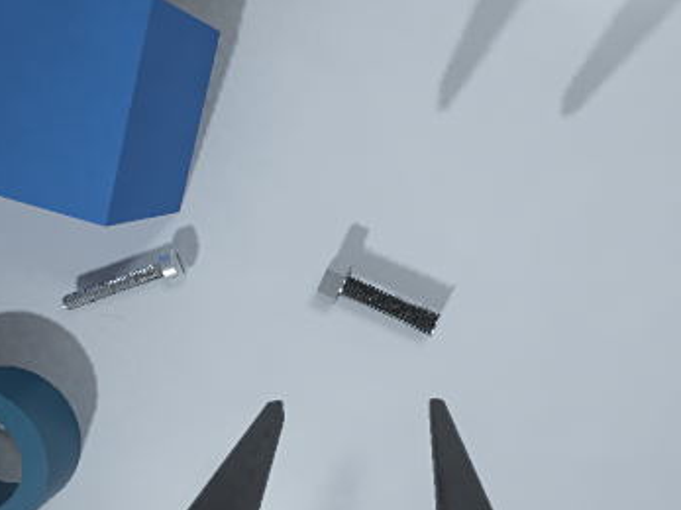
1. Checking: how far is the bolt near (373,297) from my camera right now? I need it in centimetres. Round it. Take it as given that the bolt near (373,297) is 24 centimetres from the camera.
24 centimetres
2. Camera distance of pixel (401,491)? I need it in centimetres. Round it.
26 centimetres
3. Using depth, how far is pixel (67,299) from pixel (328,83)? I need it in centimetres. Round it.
12 centimetres
